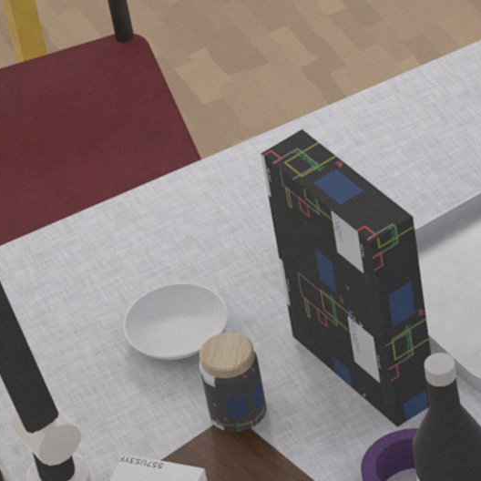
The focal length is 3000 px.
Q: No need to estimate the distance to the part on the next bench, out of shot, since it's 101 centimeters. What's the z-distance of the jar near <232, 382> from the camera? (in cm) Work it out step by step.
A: Physical size ≈ 6.3 cm
Endpoints: (204, 387), (260, 376)
Apparent size = √((260 - 204)² + (387 - 376)²) = 57 px
Distance = focal length · physical size / apparent size = 3000 · 6.3 / 57 = 331.6 cm
